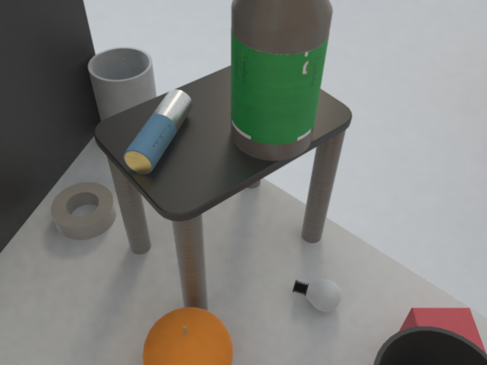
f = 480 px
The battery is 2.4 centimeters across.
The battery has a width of 2.4 centimeters.
